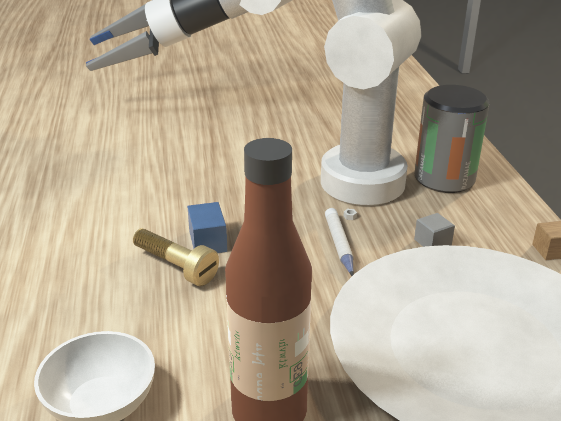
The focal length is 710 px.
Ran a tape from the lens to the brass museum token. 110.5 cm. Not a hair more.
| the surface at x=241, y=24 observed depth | 136.6 cm |
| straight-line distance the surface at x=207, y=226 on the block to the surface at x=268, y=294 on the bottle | 26.5 cm |
